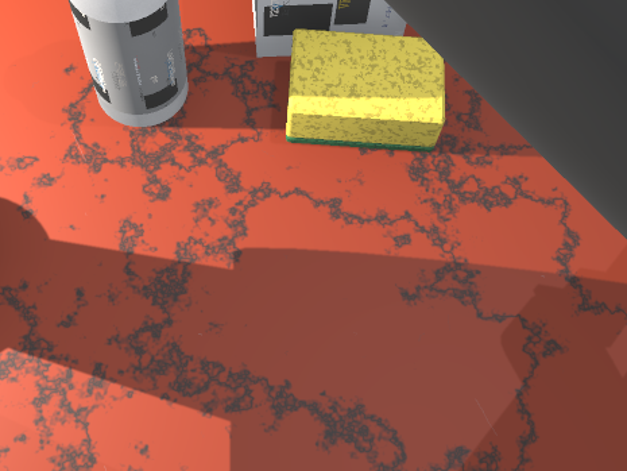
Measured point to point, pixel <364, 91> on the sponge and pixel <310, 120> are 36 mm apart.
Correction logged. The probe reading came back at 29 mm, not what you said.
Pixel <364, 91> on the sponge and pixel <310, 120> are 29 mm apart.
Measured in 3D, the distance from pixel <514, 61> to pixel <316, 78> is 312 mm.
